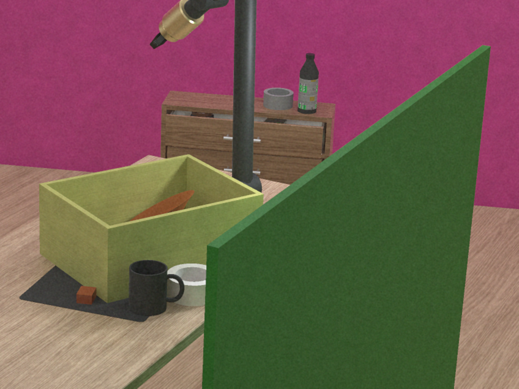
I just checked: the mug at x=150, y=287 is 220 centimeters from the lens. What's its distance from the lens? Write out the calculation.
Depth: about 220.0 cm (your figure)
So the depth is 220.0 cm.
